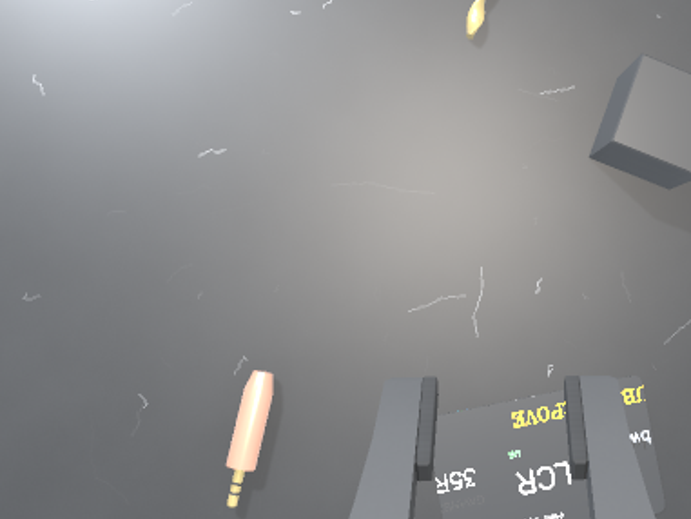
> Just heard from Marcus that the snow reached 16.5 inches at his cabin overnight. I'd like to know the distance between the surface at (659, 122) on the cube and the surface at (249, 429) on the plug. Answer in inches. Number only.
7.3
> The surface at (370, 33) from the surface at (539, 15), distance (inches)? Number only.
2.7
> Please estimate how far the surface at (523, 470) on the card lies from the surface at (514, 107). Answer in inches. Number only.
5.6
